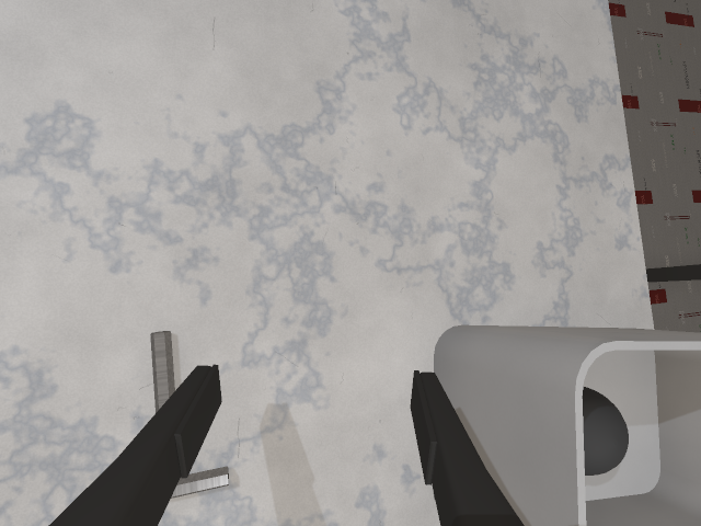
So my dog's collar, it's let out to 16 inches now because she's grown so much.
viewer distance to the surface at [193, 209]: 7 inches.
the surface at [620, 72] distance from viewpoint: 55 inches.
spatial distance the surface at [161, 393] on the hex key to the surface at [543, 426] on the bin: 6 inches.
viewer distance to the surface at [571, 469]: 4 inches.
